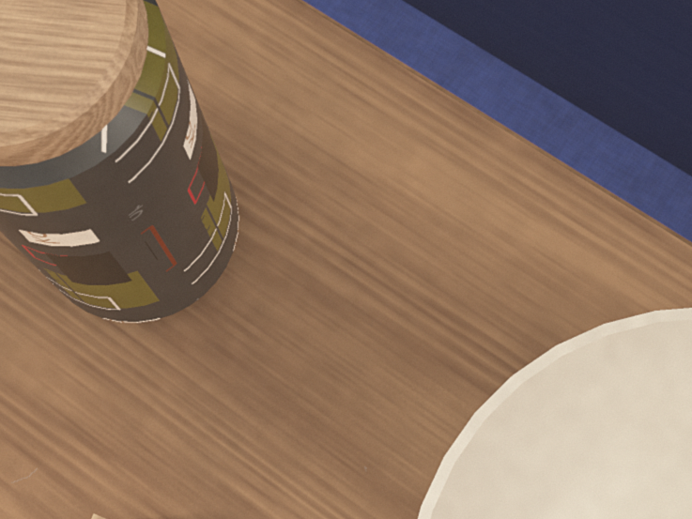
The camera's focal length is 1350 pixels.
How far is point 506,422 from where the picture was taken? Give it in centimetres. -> 34.9 cm
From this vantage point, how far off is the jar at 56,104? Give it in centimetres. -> 26.6 cm
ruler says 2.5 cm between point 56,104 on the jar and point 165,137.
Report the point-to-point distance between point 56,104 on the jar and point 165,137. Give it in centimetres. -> 2.5 cm
